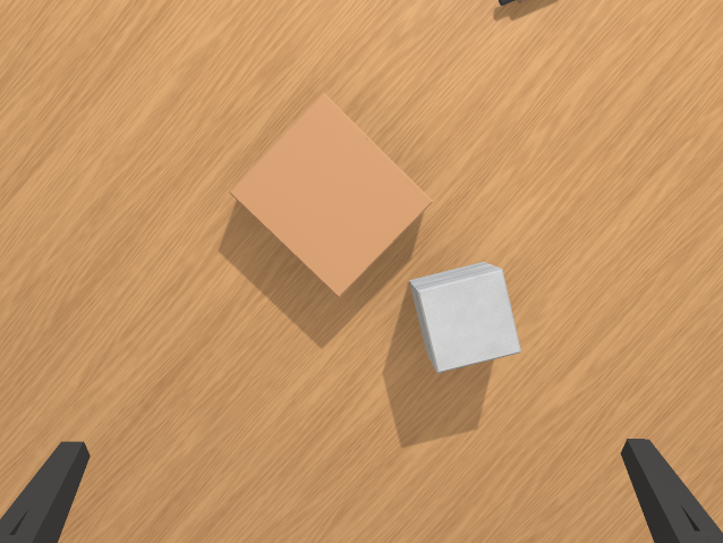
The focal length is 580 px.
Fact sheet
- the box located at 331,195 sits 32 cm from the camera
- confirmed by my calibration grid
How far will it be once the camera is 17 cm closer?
15 cm
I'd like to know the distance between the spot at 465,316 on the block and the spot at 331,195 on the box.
9.8 cm
